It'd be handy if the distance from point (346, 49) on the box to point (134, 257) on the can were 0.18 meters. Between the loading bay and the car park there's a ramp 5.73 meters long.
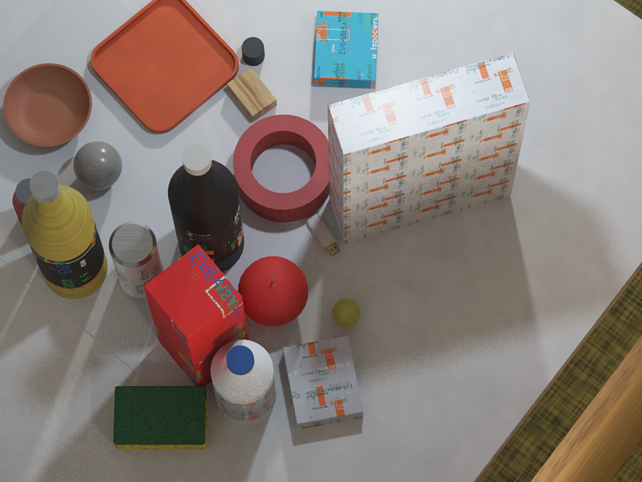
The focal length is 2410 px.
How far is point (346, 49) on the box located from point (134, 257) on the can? 0.38 meters
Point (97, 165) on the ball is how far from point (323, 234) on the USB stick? 0.27 meters
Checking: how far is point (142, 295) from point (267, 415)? 0.2 meters
